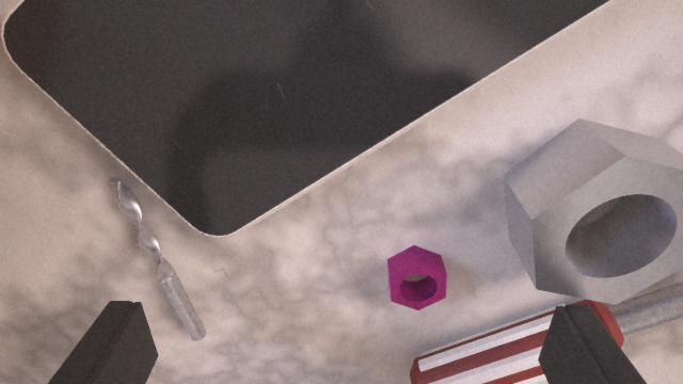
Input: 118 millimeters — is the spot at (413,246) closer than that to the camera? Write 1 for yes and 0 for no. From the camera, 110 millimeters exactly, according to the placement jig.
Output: 1
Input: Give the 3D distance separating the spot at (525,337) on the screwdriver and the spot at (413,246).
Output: 40 millimeters
